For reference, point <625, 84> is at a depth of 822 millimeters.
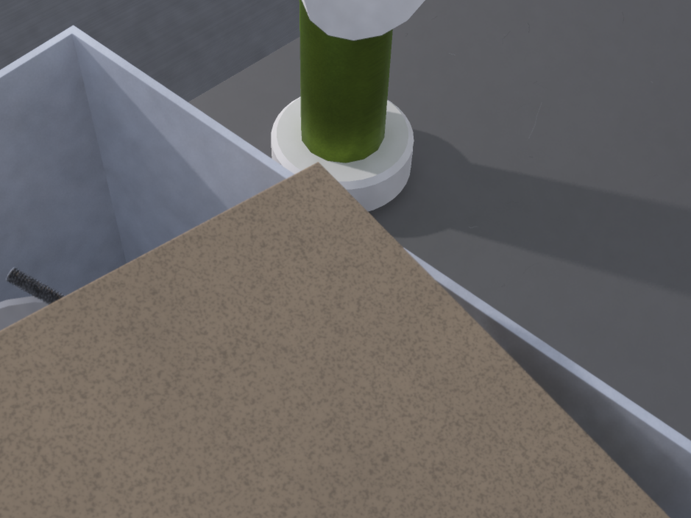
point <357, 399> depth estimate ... 342 millimeters
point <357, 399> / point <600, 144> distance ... 496 millimeters
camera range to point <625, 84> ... 822 millimeters
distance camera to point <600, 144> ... 779 millimeters
